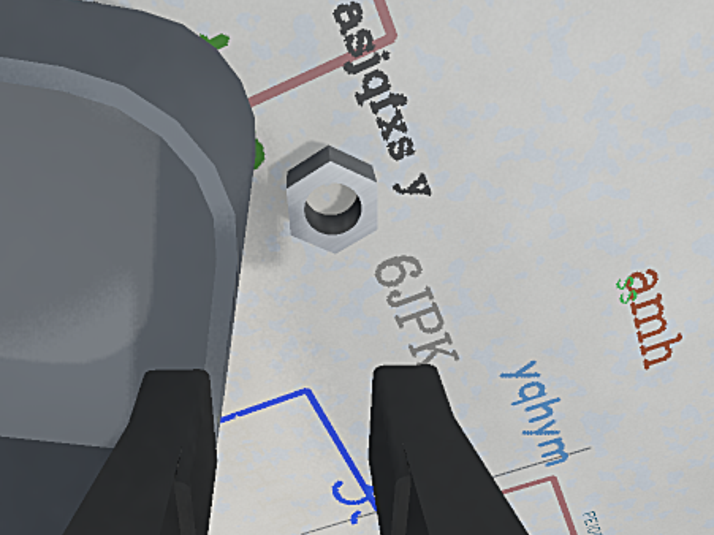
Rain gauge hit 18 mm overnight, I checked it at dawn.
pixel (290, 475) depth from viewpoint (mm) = 190
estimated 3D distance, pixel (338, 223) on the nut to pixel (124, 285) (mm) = 55
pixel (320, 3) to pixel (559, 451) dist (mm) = 145
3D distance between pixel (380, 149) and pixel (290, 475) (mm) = 107
